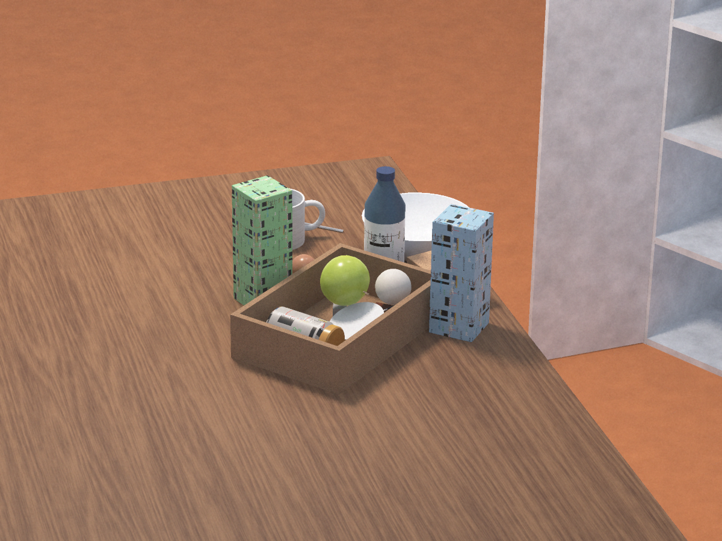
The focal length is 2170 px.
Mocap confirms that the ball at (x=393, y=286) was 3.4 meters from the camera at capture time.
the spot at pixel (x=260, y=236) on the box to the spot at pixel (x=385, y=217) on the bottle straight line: 0.21 meters
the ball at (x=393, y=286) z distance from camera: 3.4 meters
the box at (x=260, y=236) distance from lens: 3.42 meters
